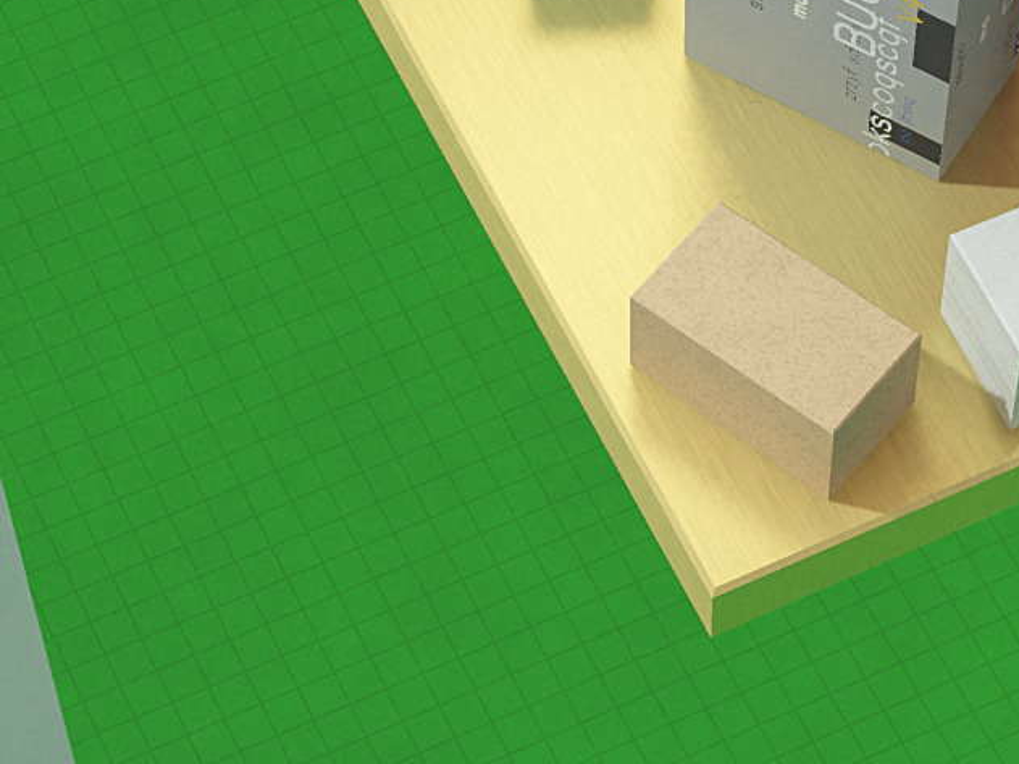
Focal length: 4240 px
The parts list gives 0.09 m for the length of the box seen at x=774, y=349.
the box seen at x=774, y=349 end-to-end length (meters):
0.09
